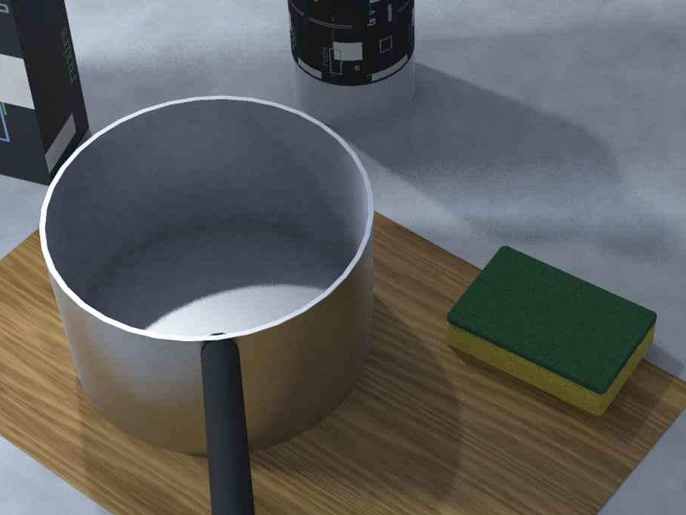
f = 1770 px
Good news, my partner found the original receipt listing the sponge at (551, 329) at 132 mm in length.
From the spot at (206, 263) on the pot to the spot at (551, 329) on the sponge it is 273 mm.
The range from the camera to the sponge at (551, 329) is 1259 mm.
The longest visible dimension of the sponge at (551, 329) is 132 mm.
